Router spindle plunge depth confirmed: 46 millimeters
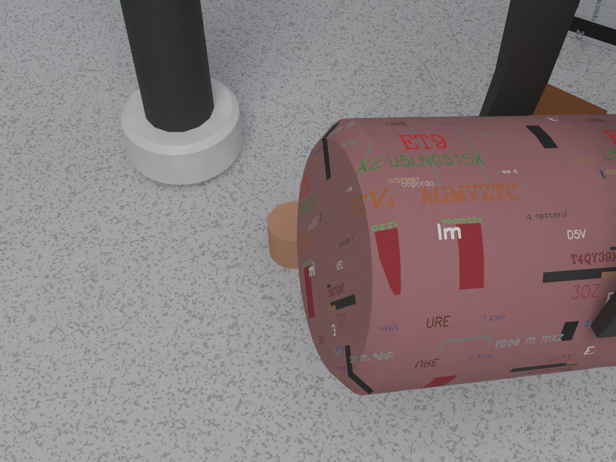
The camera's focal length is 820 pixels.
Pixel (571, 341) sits 250 millimeters from the camera.
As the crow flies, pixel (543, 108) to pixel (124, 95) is 286 millimeters.
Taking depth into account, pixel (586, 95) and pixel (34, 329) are 398 millimeters apart.
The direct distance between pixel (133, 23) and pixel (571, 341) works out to 302 millimeters.
